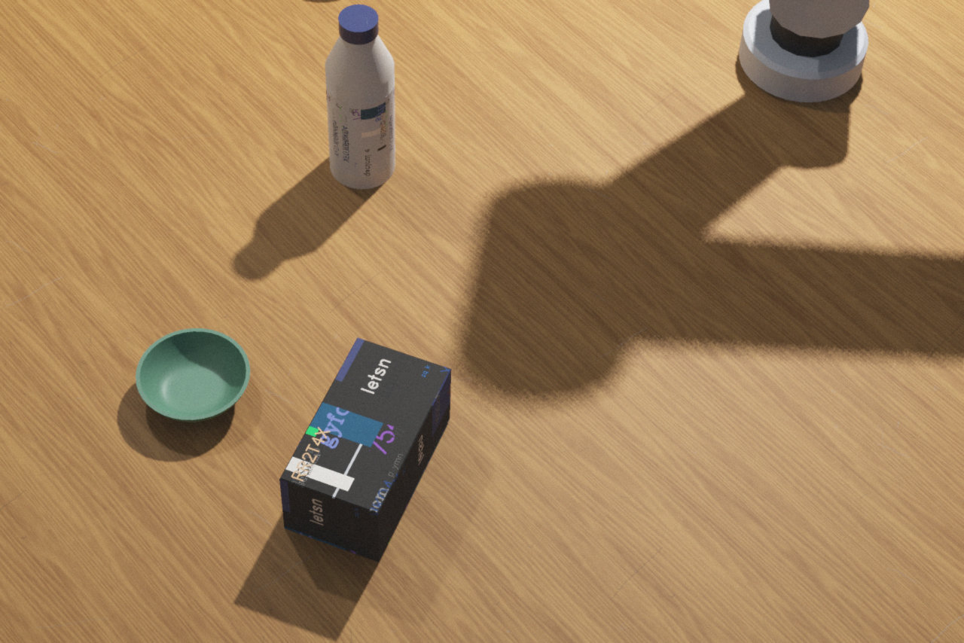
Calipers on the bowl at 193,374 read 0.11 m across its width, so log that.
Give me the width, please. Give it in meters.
0.11
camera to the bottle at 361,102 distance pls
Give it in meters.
1.96
